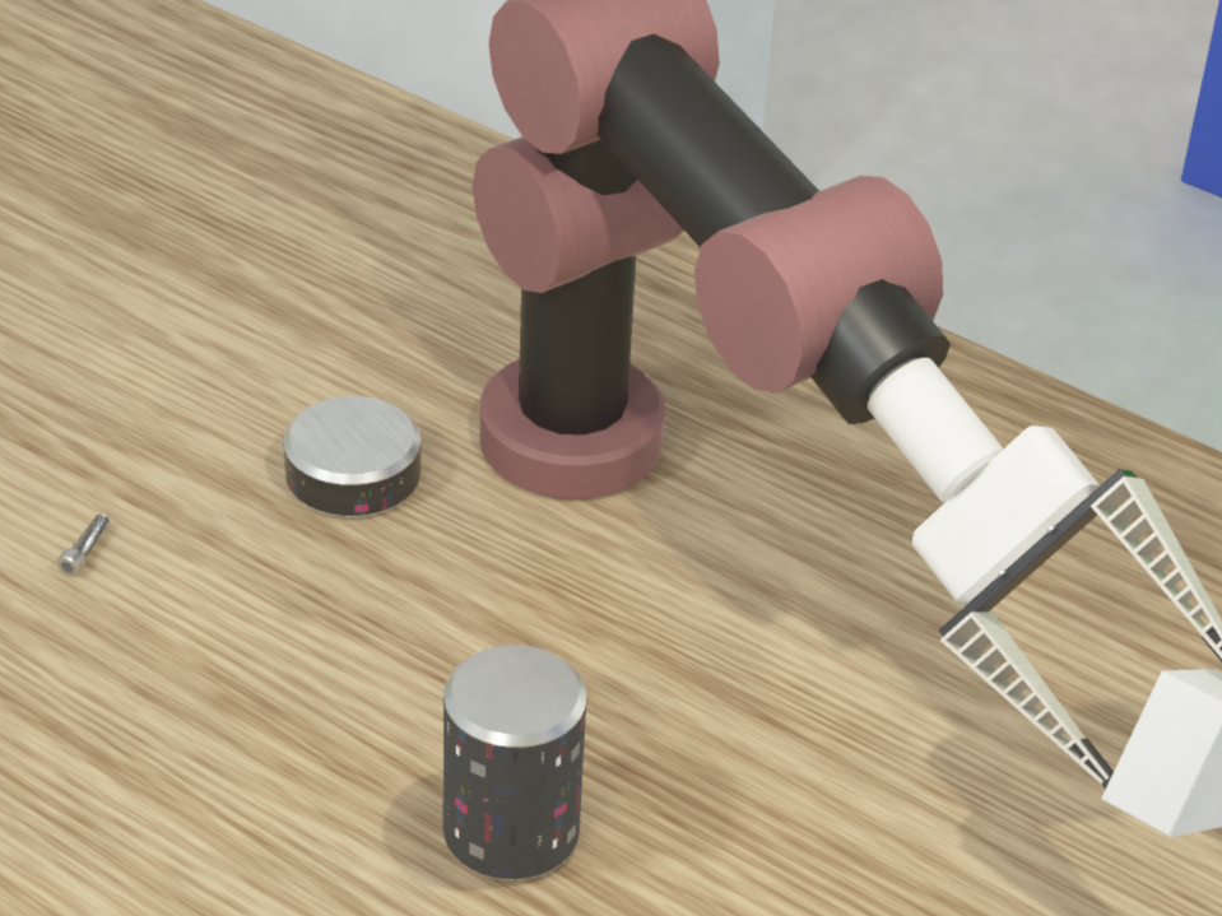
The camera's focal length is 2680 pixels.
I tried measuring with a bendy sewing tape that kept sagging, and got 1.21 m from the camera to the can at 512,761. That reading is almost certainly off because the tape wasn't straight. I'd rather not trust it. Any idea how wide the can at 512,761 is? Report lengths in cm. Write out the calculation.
Distance from the camera ≈ 139.1 cm
Opposite edges: (444, 762), (582, 762)
Apparent size = 582 - 444 = 138 px
True size = distance from the camera * apparent size / focal length = 139.1 * 138 / 2680 = 7.2 cm
